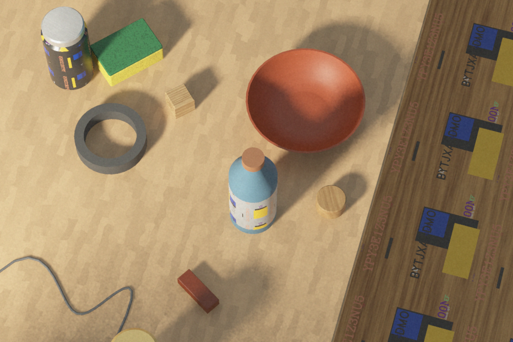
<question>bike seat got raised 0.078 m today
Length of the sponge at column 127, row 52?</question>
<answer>Around 0.1 m.</answer>
